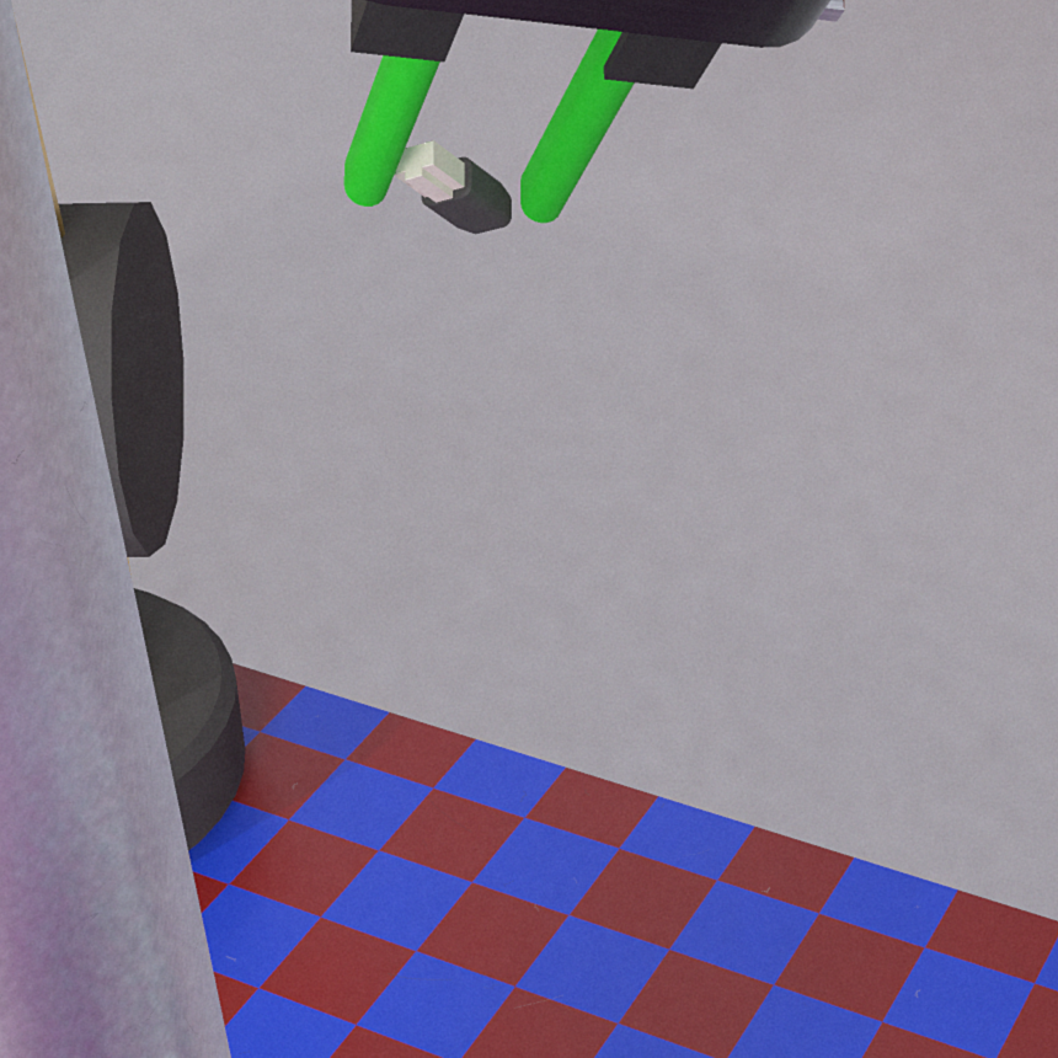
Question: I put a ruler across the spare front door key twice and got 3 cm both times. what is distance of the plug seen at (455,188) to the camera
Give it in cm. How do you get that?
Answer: Physical size ≈ 1.6 cm
Endpoints: (437, 212), (474, 162)
Apparent size = √((474 - 437)² + (212 - 162)²) = 62 px
Focal length ≈ 2440 px
Distance = focal length × physical size / apparent size = 2440 × 1.6 / 62 = 63.0 cm
